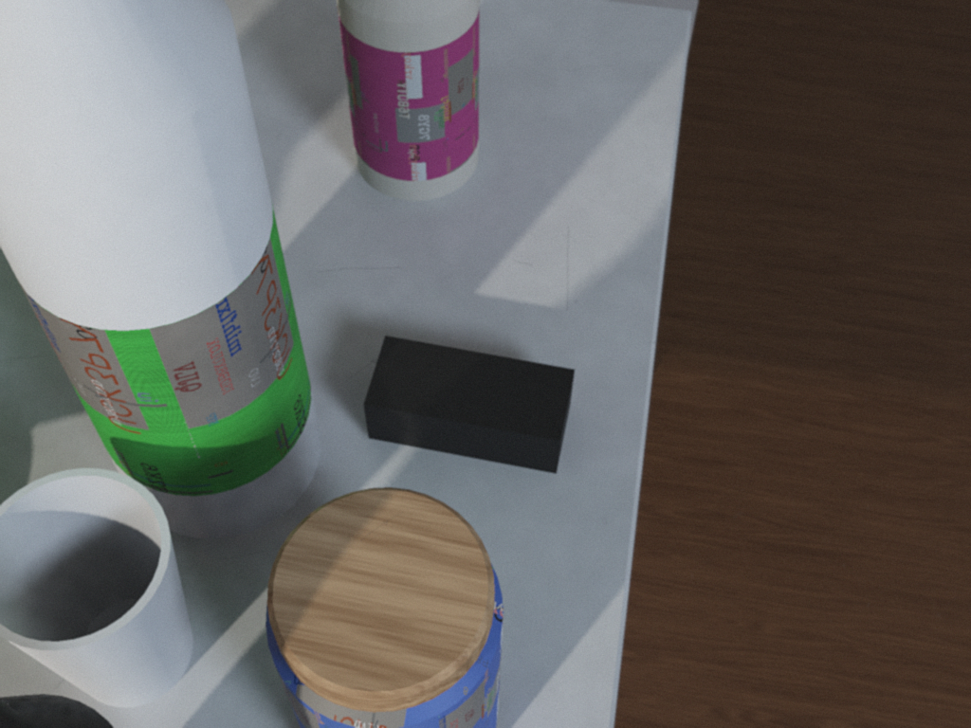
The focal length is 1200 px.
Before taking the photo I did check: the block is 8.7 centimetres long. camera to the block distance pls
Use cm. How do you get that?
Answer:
Actual size = 8.7 cm (as stated)
Endpoints: (370, 384), (566, 421)
Size in the image = √((566 - 370)² + (421 - 384)²) = 199 px
Distance = focal length × actual size / size in the image = 1200 × 8.7 / 199 = 52.5 cm
